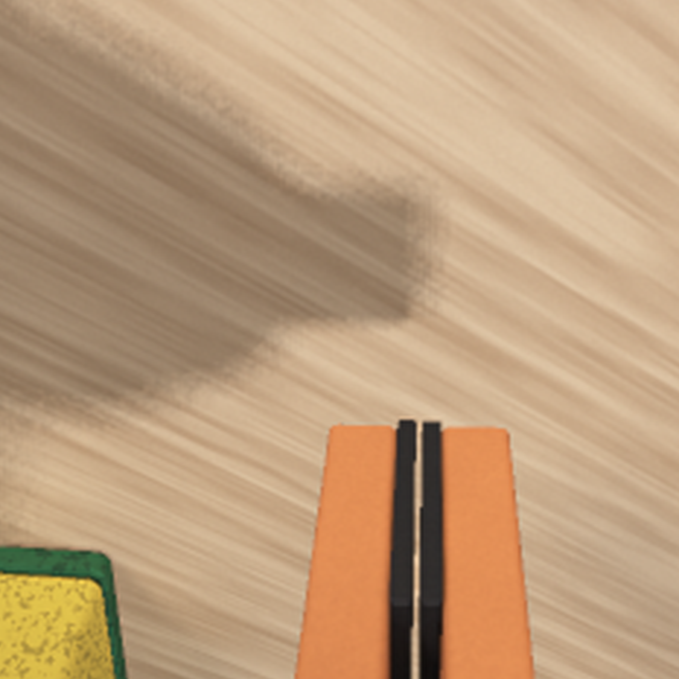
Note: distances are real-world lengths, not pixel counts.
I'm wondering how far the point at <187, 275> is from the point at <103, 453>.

49 mm

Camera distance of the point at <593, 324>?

159 mm

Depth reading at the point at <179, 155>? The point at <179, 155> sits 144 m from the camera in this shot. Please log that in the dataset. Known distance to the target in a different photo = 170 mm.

That 144 m doesn't fit this picture. I'd estimate 144 mm.

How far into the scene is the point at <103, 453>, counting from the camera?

187 mm

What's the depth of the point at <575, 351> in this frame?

163 mm

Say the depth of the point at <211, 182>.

146 mm

